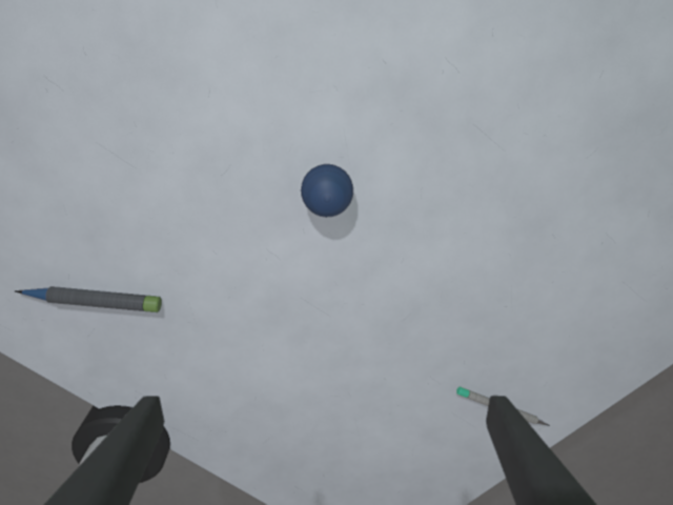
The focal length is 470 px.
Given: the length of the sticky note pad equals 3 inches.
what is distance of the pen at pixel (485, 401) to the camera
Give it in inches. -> That's 17.9 inches.
